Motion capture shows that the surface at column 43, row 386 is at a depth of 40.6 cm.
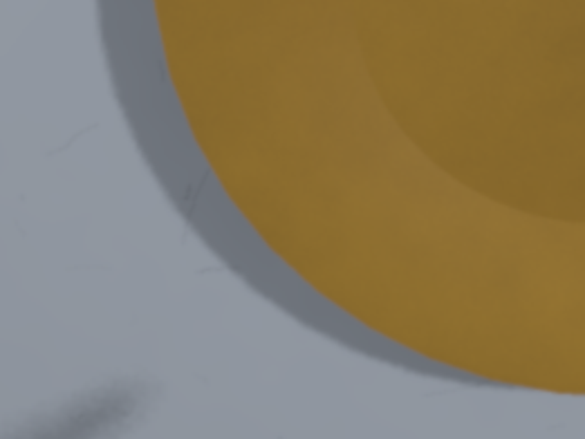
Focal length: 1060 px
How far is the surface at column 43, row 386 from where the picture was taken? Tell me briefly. 40.6 cm from the camera.
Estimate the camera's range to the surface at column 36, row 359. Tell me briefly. Depth: 39.9 cm.
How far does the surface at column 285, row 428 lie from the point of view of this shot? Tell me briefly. 38.1 cm.
